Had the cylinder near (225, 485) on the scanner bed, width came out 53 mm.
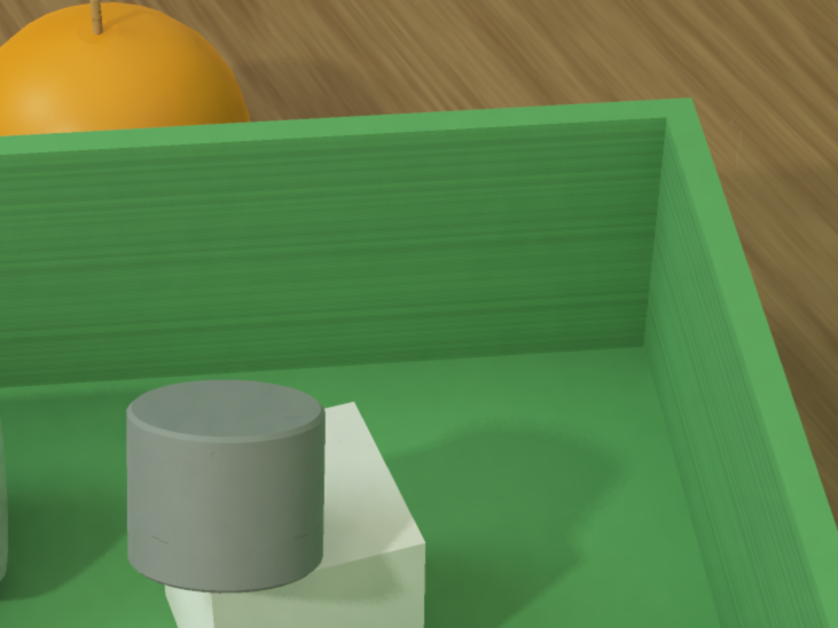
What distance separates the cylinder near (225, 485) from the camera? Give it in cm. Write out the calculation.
Physical size = 5.3 cm (your figure)
Edge pixels: (127, 486), (323, 486)
Size in the image = 323 - 127 = 196 px
Focal length ≈ 2320 px
Depth = focal length * physical size / size in the image = 2320 * 5.3 / 196 = 62.7 cm
